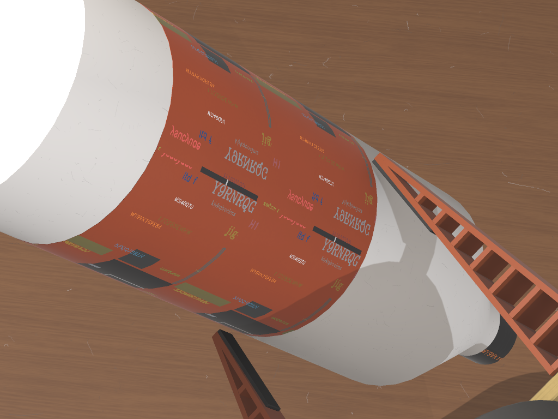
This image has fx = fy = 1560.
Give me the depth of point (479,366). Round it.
32 inches
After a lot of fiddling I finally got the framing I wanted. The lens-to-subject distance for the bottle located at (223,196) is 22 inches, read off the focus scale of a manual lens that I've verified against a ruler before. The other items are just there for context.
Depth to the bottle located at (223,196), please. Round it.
22 inches
